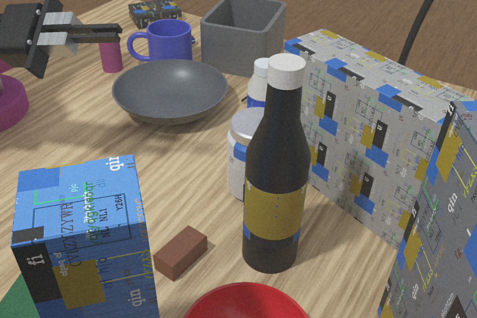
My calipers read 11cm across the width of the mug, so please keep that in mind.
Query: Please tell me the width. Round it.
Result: 11cm
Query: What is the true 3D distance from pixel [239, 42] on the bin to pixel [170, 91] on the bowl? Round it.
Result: 14cm
